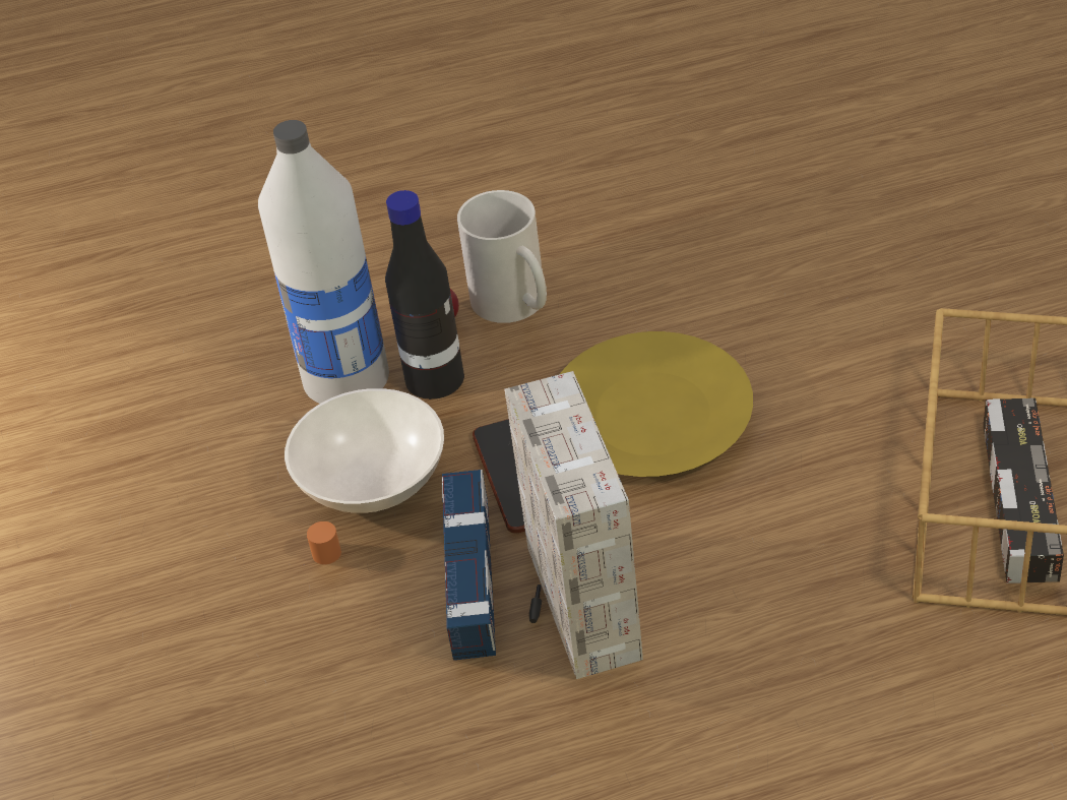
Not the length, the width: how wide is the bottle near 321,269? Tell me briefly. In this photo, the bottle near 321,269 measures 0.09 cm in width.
0.09 cm can't be right. It looks like about 0.09 meters.

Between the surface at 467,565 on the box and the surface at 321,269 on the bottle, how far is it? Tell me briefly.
roughly 0.32 meters

